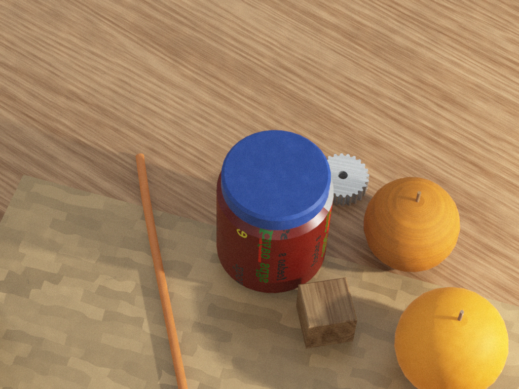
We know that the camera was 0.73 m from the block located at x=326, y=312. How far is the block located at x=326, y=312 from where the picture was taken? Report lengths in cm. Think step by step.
Depth ≈ 73.0 cm (given)
No estimate is needed, so the answer is 73.0 cm.
